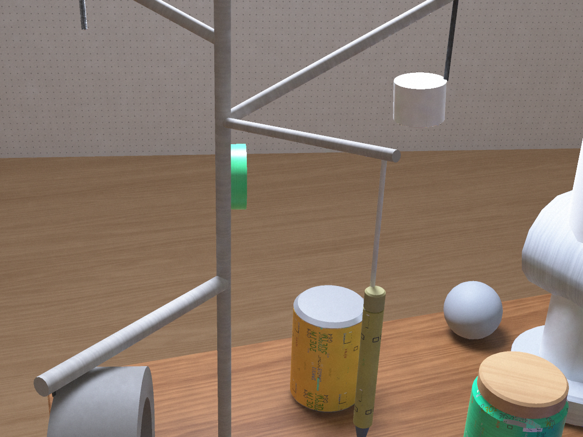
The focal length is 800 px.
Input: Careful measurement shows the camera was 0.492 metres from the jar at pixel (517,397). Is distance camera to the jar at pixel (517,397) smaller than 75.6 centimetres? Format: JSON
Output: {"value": true}
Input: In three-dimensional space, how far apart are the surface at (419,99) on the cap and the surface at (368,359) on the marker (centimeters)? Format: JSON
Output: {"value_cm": 15.9}
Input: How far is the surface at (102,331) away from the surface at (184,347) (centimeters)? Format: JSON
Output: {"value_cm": 18.8}
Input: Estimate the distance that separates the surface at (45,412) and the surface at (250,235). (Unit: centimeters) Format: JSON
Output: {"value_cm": 79.4}
